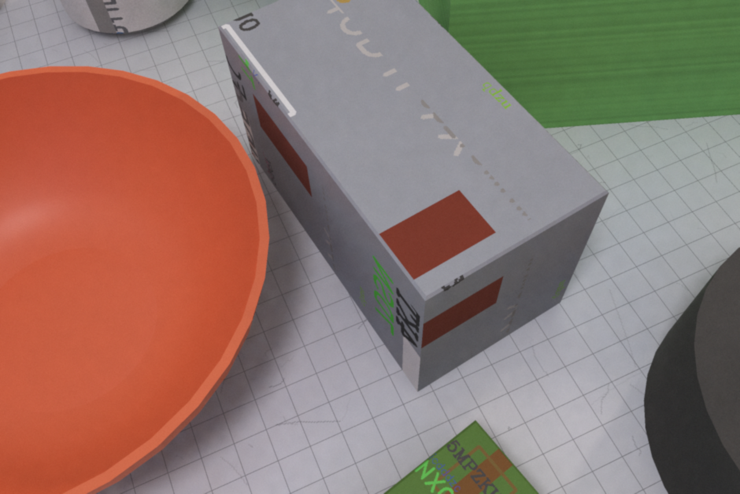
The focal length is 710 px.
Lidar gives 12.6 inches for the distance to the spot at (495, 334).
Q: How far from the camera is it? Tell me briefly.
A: Using the given value, 12.6 inches.
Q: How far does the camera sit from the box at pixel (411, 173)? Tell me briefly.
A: Depth: 10.7 inches.
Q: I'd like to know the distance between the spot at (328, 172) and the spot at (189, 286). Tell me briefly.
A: 4.3 inches
